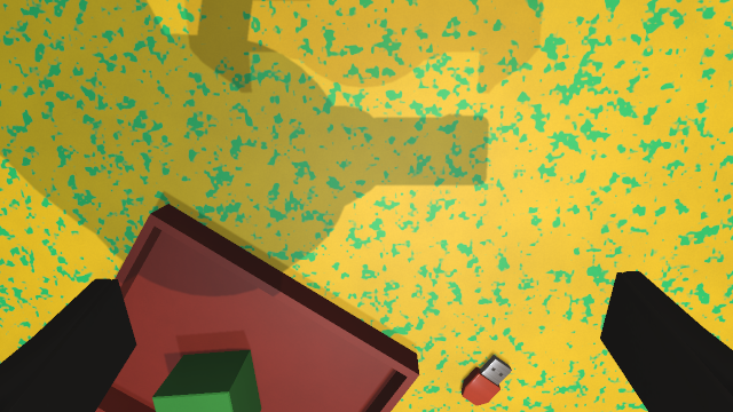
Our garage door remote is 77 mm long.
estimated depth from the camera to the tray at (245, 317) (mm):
260
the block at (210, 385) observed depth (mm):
235
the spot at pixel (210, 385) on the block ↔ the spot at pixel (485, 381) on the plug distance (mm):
145
